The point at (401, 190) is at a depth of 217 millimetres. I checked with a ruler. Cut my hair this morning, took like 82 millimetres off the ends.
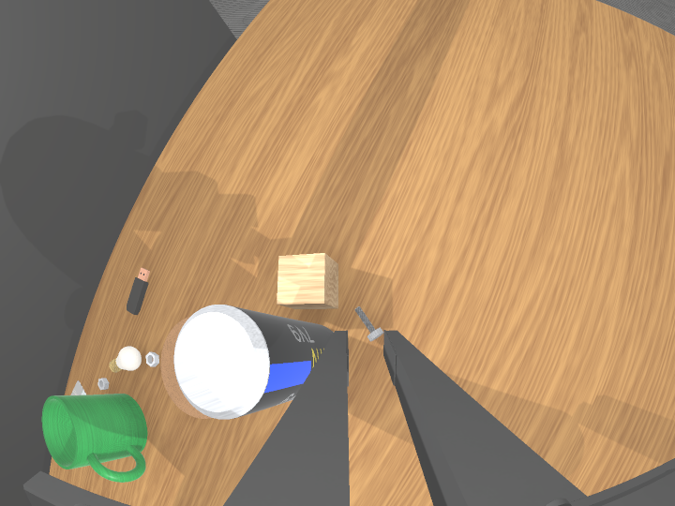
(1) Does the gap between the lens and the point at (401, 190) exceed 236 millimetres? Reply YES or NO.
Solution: NO.
